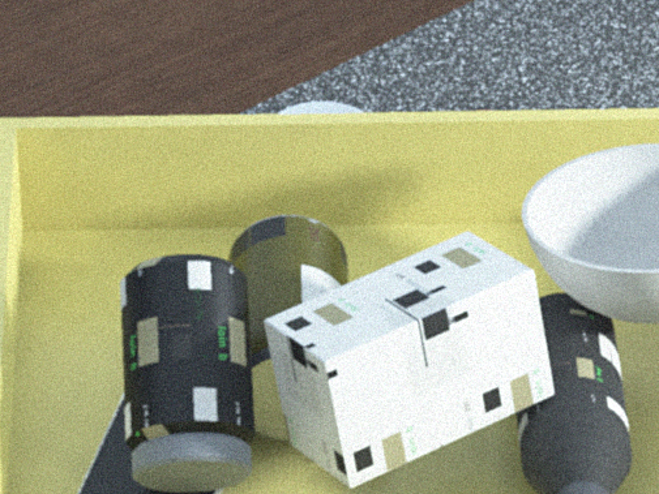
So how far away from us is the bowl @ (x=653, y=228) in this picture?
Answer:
about 6.9 feet
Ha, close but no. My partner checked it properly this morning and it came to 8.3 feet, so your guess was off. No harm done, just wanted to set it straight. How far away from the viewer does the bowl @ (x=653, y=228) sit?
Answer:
8.3 feet
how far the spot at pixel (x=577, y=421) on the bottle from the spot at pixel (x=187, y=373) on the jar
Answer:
about 0.8 feet
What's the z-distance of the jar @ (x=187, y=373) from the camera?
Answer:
about 7.7 feet
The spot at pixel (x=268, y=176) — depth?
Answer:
about 8.6 feet
